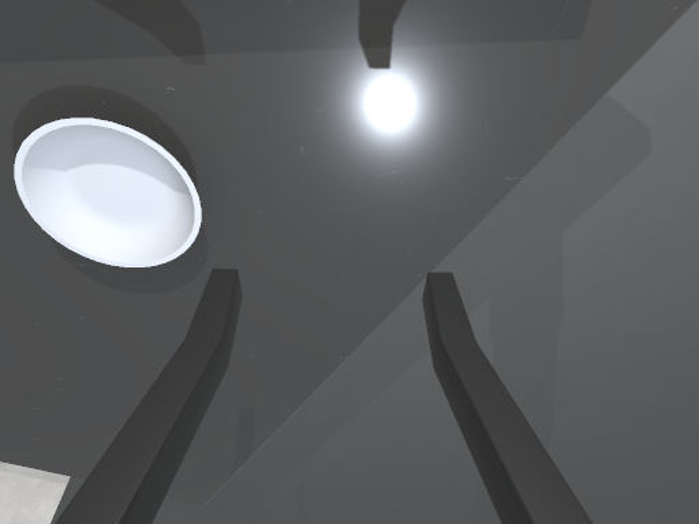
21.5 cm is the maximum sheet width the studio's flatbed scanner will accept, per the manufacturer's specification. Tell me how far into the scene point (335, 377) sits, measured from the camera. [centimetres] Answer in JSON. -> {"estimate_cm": 182.7}
